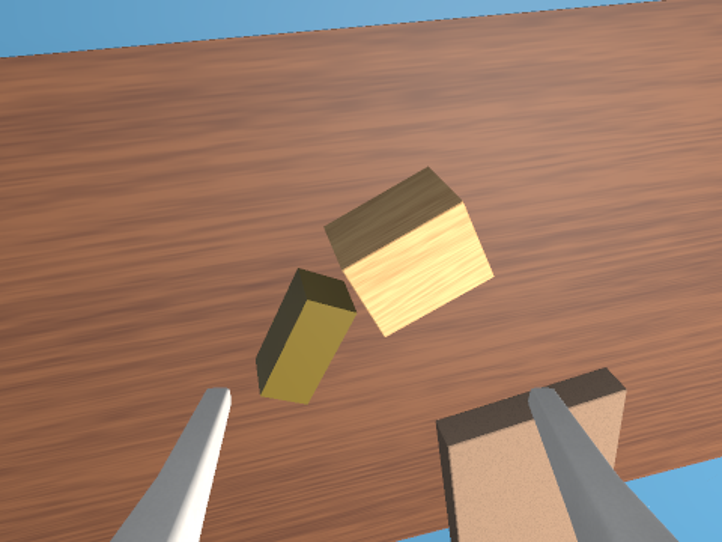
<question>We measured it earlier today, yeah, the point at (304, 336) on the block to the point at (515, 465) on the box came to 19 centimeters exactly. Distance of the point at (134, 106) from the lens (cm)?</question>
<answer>20.2</answer>
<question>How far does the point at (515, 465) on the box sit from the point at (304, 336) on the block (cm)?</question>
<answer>19</answer>
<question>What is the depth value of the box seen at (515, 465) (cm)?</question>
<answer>34.8</answer>
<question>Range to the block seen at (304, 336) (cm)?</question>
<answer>24.4</answer>
